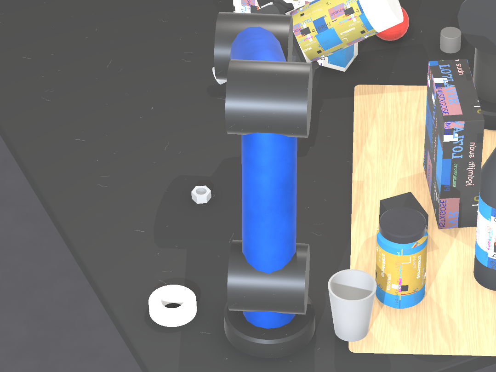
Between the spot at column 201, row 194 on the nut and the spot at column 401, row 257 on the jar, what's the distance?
Roughly 0.39 m.
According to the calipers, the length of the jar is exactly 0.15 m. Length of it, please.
0.15 m.
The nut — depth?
Roughly 3.12 m.
